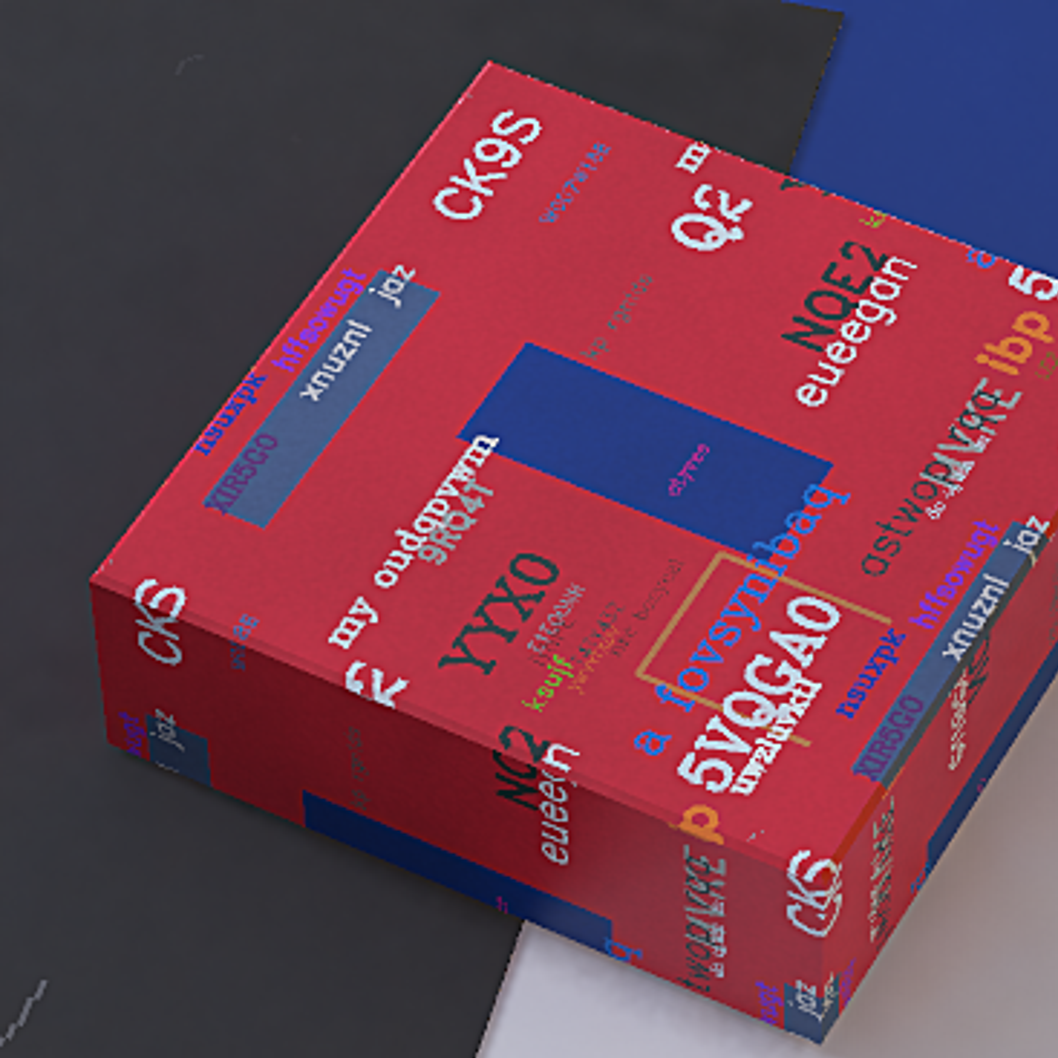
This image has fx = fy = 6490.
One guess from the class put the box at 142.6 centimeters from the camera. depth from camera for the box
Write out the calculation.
Real size ≈ 8.7 cm
Edges: (252, 369), (1038, 702)
Size in pixels = √((1038 − 252)² + (702 − 369)²) = 854 px
Distance = focal length × real size / size in pixels = 6490 × 8.7 / 854 = 66.1 cm
